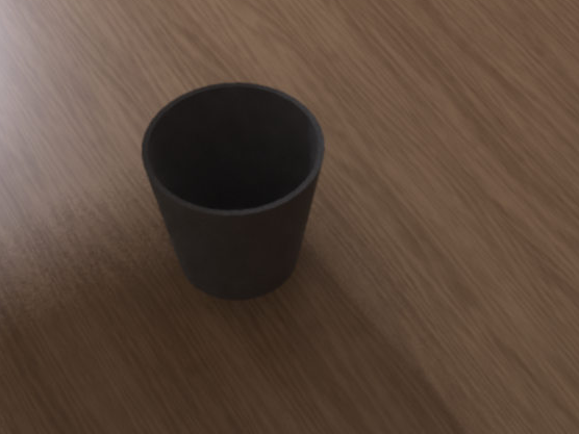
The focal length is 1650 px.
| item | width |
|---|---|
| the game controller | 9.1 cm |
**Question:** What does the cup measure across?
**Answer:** 8.5 cm

